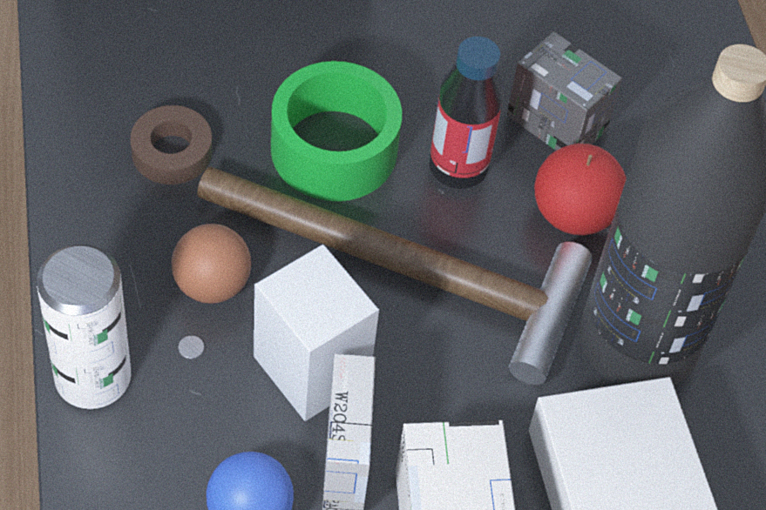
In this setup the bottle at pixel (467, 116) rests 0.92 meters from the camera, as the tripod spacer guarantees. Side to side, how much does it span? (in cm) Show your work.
Distance from the camera = 92.0 cm (from the question)
Edge pixels: (437, 107), (498, 118)
Span in the image = sqrt((498 - 437)^2 + (118 - 107)^2) = 62 px
Focal length ≈ 1650 px
True span = distance from the camera * span in the image / focal length = 92.0 * 62 / 1650 = 3.5 cm
